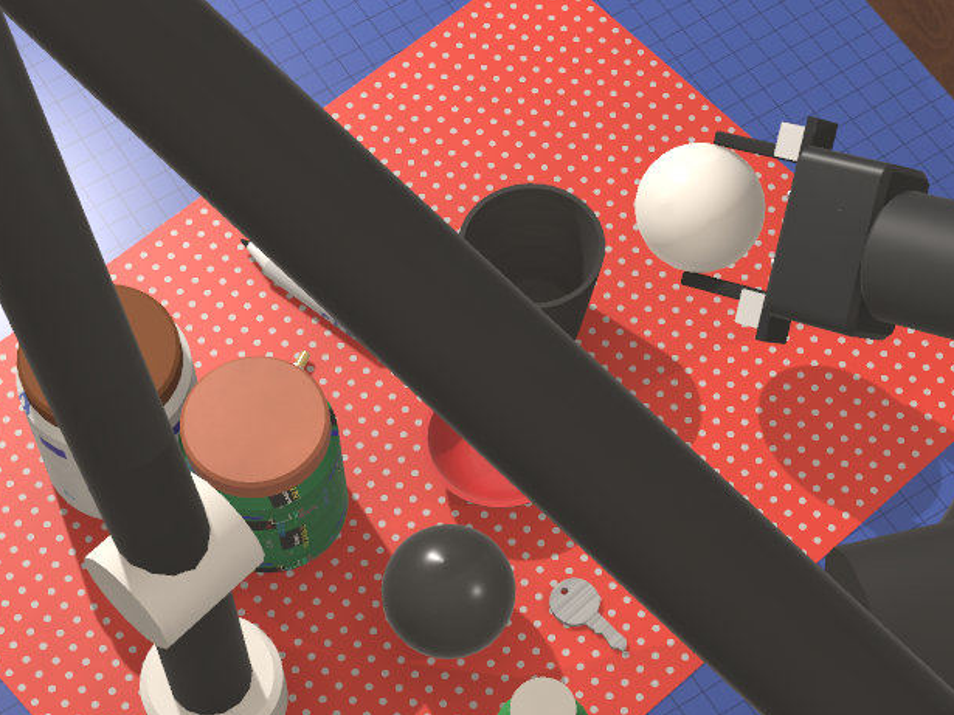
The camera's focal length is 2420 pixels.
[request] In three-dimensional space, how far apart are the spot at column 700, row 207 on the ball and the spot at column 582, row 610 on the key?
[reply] About 213 mm.
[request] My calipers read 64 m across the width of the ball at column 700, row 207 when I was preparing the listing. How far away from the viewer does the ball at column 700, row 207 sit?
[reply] 1194 mm or so.
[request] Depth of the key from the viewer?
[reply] The camera is 1229 mm from the key.
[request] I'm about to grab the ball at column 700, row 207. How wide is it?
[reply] It looks closer to 64 mm, so I'd double-check that 64 m.
